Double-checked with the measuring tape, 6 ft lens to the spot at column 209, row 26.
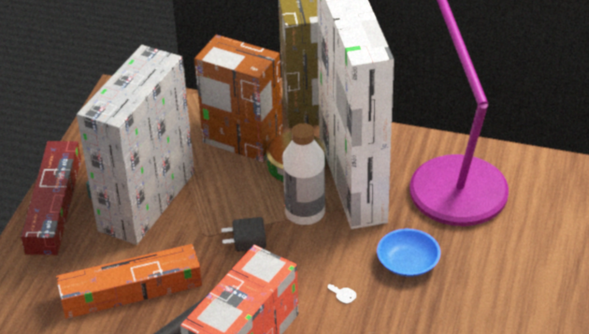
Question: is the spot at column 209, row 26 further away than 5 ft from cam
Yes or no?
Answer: Yes

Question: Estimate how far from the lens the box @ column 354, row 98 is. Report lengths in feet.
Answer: 4 ft

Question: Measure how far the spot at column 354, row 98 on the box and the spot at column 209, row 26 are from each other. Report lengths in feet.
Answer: 2 ft

